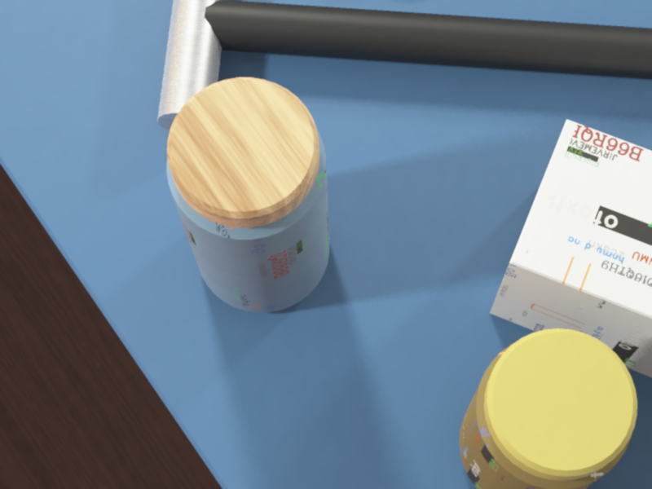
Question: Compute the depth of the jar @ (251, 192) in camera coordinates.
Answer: 49.4 centimeters

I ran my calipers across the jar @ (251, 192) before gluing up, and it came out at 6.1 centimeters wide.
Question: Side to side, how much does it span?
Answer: 6.1 centimeters

